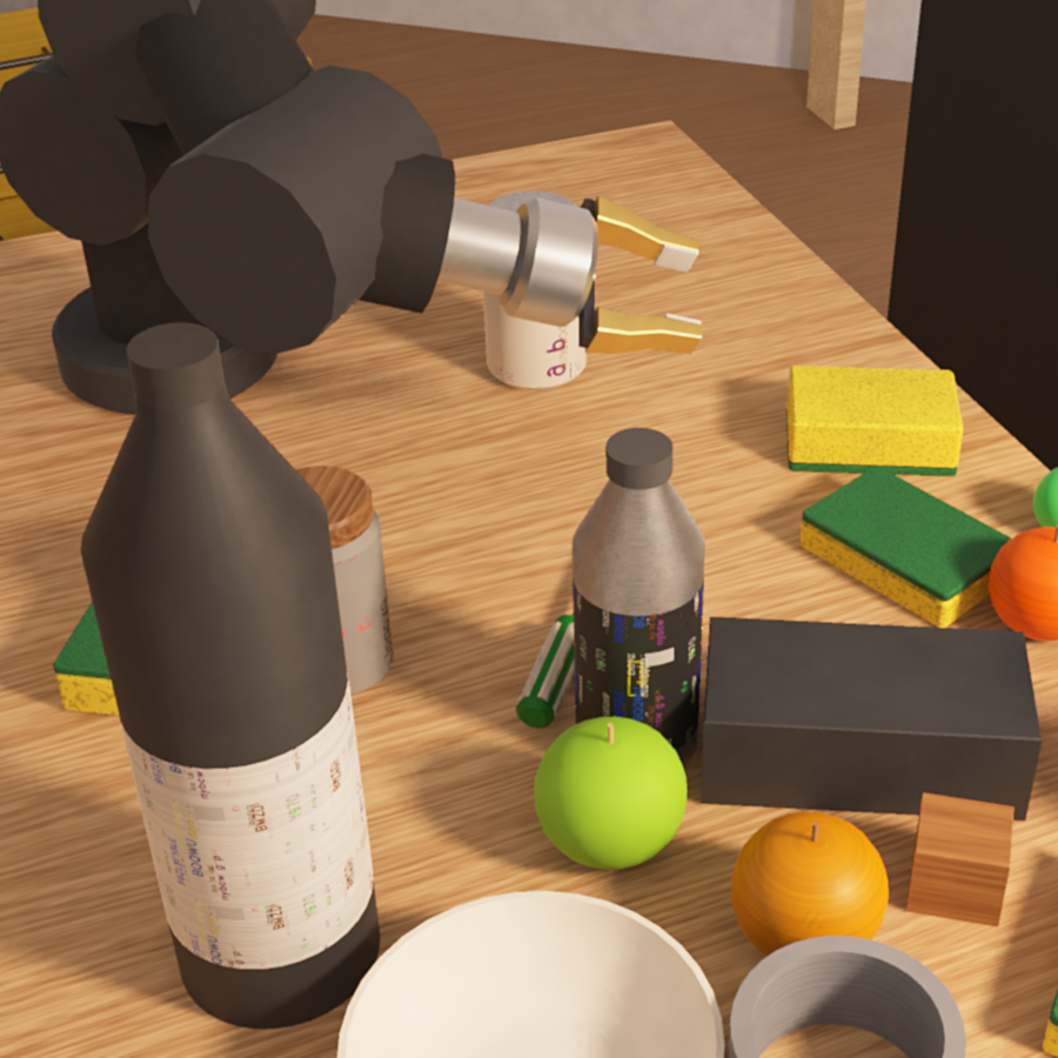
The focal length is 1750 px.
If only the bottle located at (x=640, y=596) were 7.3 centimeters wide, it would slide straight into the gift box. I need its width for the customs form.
6 centimeters
